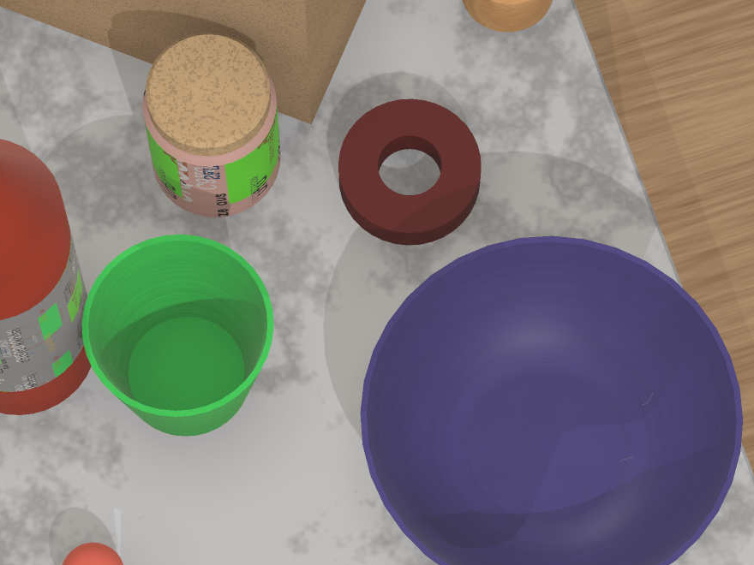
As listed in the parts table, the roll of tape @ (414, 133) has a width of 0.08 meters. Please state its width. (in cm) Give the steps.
Real span ≈ 8.0 cm (from the question)
Answer: 8.0 cm
